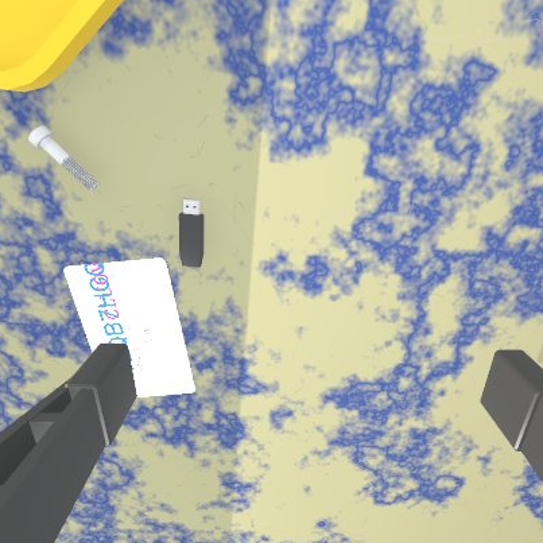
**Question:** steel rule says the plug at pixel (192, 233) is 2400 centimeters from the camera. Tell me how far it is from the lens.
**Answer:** About 18.7 centimeters, going by the photo. Is 2400 centimeters a typo?

